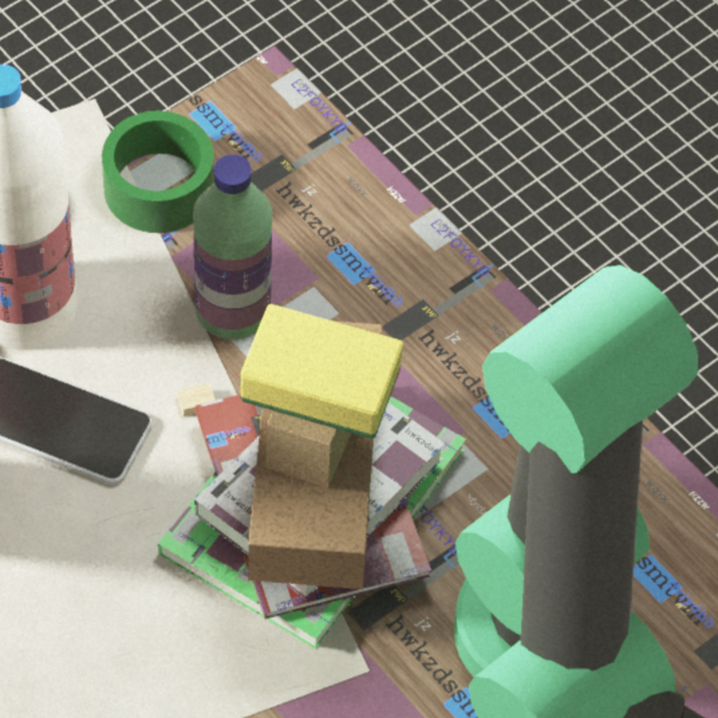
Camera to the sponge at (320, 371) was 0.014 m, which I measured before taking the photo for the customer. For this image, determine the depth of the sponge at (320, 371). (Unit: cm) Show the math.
0.014 m can't be right, so I'll go by the picture.
Physical size ≈ 11.2 cm
Endpoints: (250, 351), (392, 391)
Size in pixels = sqrt((392 - 250)^2 + (391 - 351)^2) = 148 px
Focal length ≈ 2850 px
Distance = focal length * physical size / size in pixels = 2850 * 11.2 / 148 = 215.7 cm
